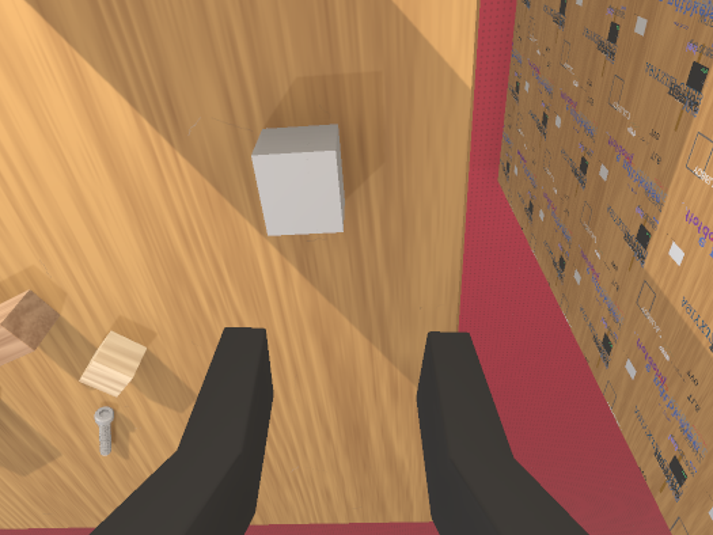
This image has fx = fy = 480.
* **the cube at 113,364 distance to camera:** 0.35 metres
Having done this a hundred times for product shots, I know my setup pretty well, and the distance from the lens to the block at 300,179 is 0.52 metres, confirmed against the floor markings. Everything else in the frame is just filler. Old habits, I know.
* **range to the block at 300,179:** 0.52 metres
